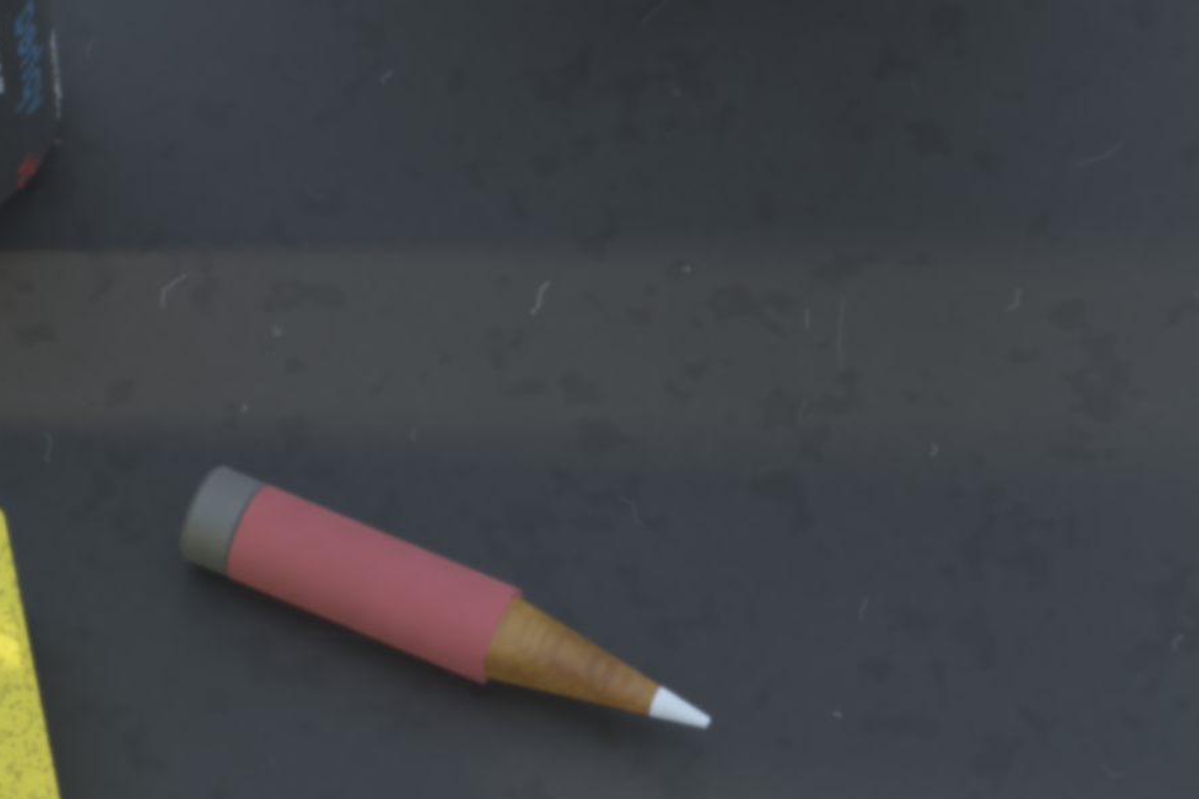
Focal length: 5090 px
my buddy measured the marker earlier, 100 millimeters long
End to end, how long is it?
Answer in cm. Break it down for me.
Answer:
Physical span ~ 10.0 cm (your figure)
Answer: 10.0 cm
